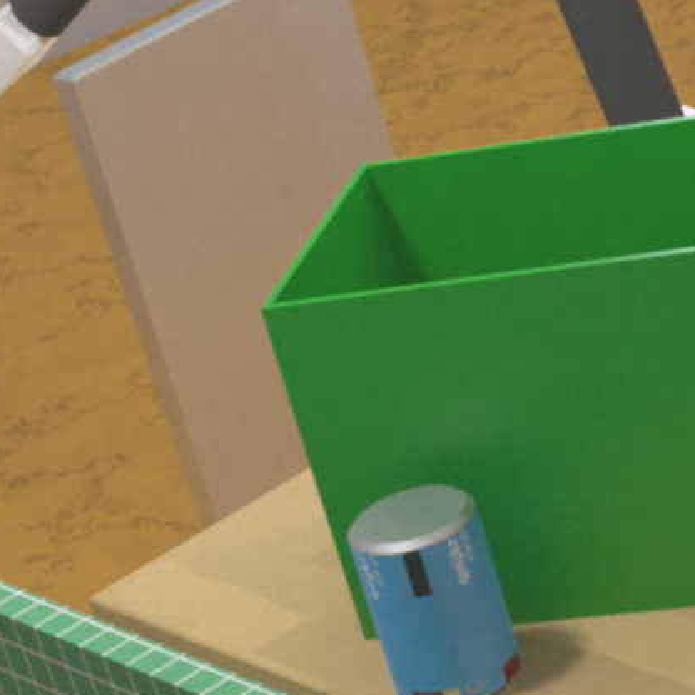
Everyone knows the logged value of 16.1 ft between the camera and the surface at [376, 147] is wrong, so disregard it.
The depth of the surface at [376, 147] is 12.3 ft.
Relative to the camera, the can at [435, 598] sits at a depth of 7 ft.
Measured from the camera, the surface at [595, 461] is 7.2 ft away.
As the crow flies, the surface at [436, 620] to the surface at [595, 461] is 0.4 ft.
